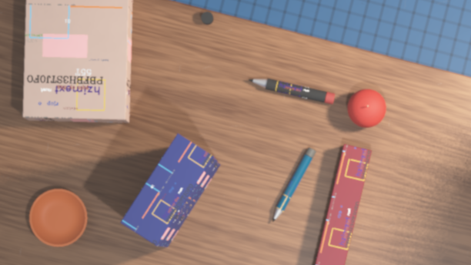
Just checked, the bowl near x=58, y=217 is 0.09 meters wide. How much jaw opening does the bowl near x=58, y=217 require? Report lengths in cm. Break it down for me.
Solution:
Physical size ≈ 9.0 cm (as stated)
There's nothing to calculate: the width is 9.0 cm.
